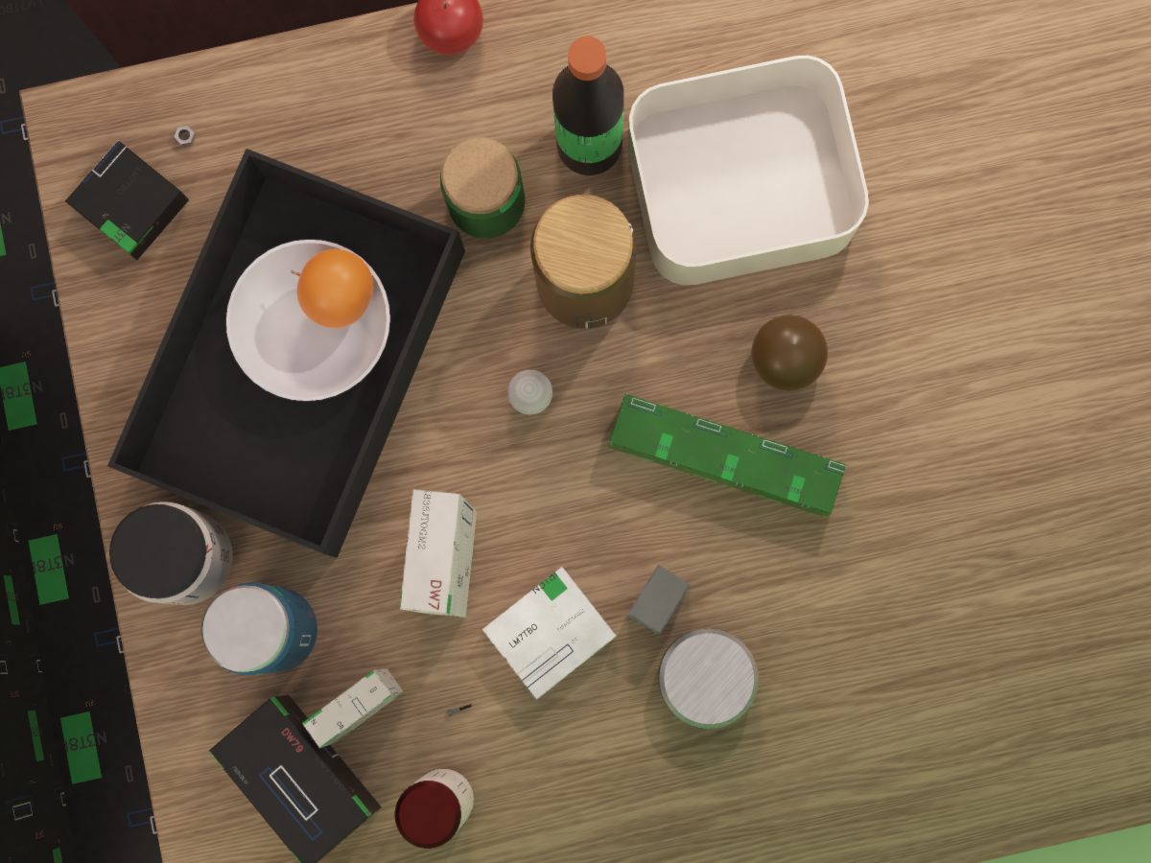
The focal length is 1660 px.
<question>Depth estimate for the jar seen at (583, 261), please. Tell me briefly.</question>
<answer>Roughly 1.35 meters from the viewpoint.</answer>
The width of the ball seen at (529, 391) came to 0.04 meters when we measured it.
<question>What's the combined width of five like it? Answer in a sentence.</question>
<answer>Going by the figure you gave, it's 0.2 meters.</answer>
